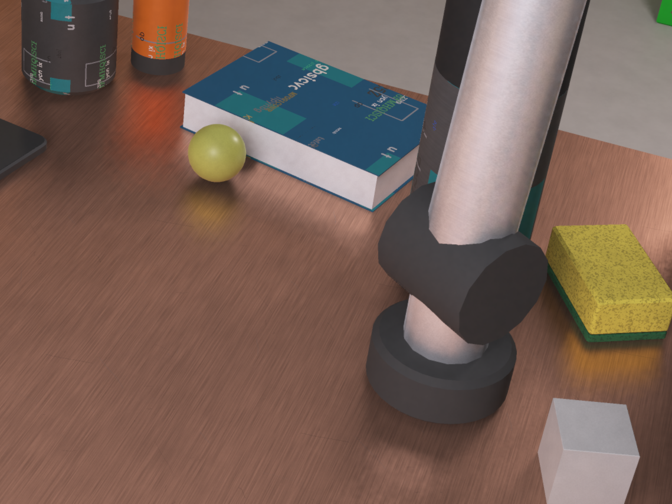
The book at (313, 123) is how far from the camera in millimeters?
1063 millimeters.
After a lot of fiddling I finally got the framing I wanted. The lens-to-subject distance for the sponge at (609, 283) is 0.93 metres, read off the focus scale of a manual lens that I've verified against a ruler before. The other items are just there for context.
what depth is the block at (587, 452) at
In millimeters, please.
776 millimeters.
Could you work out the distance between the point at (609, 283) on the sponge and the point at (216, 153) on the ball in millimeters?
294 millimeters.
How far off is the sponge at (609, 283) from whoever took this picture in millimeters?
930 millimeters.
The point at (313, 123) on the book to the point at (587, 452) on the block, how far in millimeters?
387 millimeters.
